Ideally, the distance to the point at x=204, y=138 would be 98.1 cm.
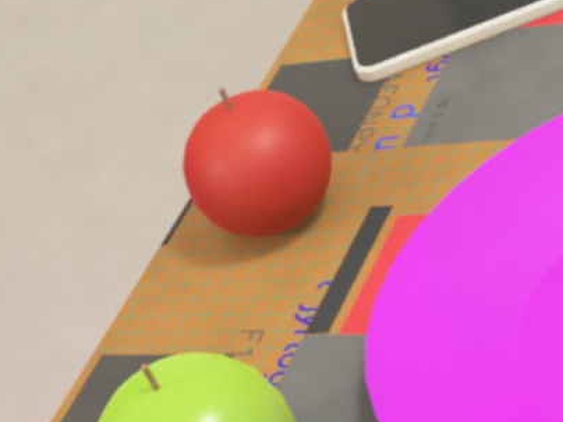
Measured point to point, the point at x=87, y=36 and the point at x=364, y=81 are 222.1 cm apart.
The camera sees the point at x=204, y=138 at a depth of 74.1 cm.
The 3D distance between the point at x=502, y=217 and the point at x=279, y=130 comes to 10.1 cm.
